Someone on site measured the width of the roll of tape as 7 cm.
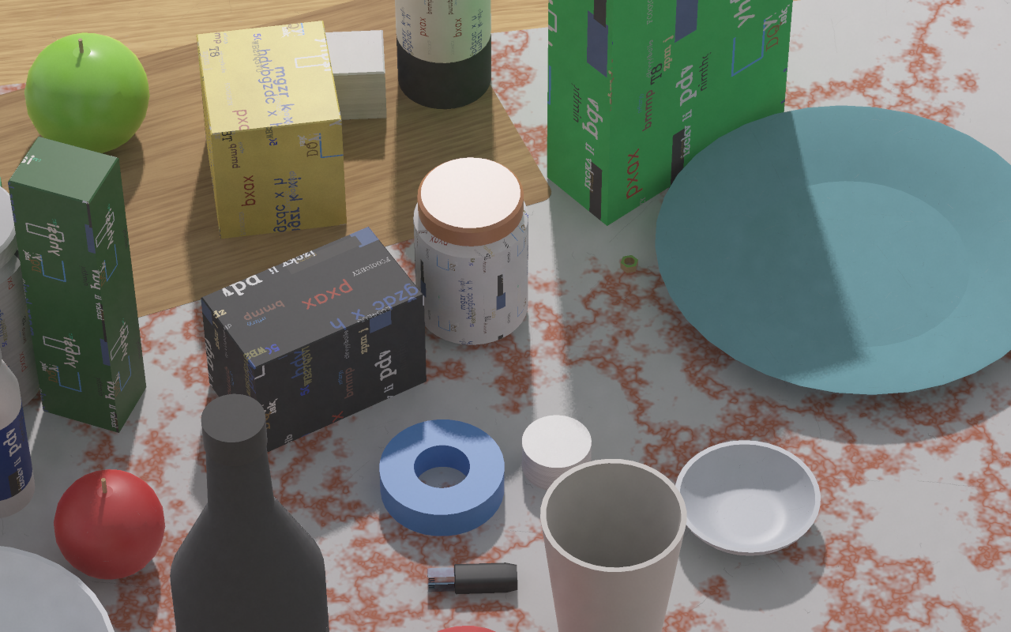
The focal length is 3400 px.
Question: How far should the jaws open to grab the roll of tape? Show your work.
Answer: Actual size ≈ 7.0 cm (as stated)
Answer: 7.0 cm
